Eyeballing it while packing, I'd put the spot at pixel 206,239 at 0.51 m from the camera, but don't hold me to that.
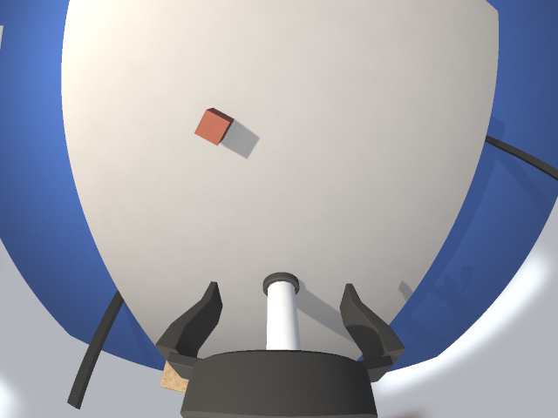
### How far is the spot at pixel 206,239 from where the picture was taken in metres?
Close to 0.453 m.

